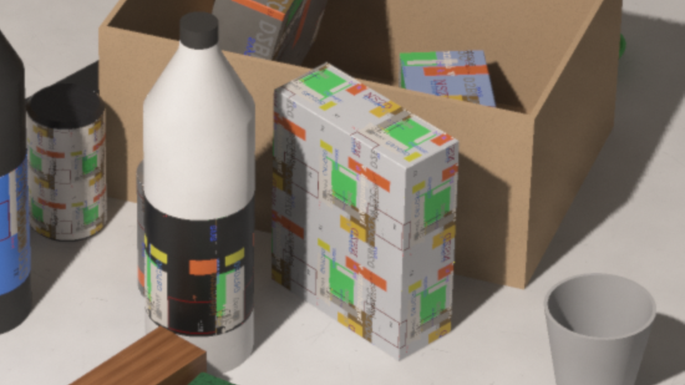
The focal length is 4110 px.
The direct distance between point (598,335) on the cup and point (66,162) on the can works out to 0.47 metres.
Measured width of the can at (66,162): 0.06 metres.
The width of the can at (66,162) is 0.06 metres.
